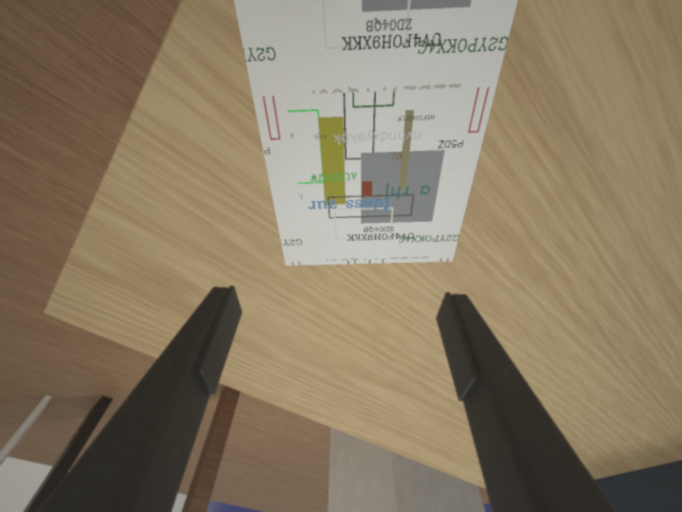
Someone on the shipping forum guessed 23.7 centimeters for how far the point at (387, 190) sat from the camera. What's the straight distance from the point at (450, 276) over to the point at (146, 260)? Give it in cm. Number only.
38.8

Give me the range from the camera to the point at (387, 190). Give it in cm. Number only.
31

